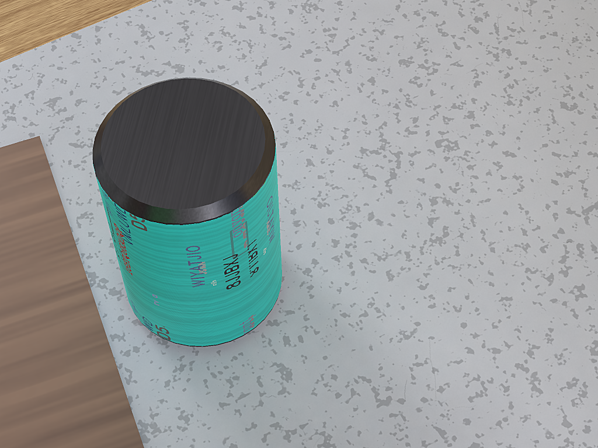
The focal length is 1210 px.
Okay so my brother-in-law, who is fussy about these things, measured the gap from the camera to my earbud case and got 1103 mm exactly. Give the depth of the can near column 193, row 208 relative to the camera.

About 468 mm.

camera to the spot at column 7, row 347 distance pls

About 557 mm.

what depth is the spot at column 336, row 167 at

About 614 mm.

